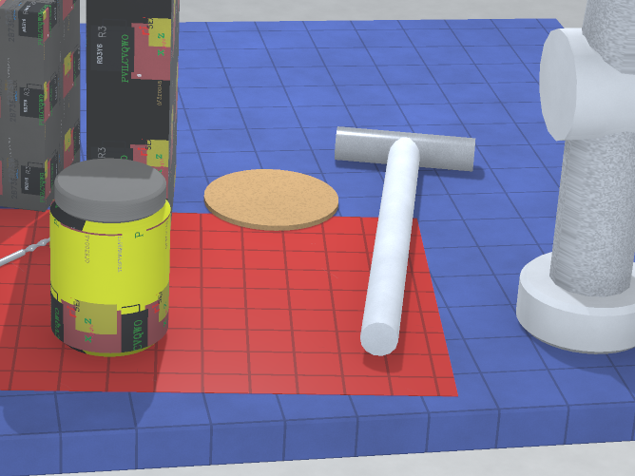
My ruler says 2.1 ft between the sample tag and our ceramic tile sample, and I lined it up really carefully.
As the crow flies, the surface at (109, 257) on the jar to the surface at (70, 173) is 0.2 ft.
